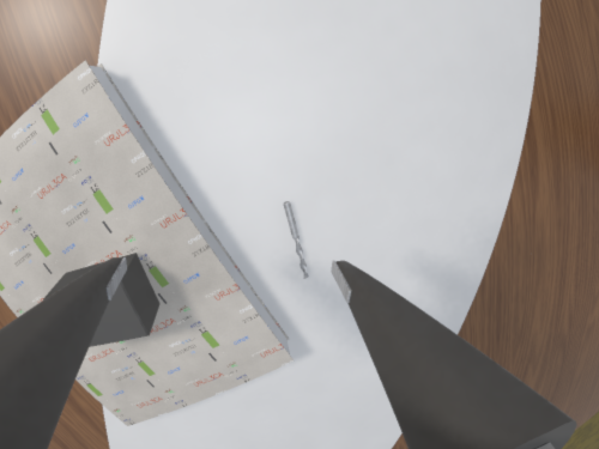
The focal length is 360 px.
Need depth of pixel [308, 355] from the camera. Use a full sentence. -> The camera sees pixel [308, 355] at a depth of 11.4 inches.
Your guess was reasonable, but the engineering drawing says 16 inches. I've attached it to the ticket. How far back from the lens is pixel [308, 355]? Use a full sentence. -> The distance from the camera to pixel [308, 355] is 16 inches.
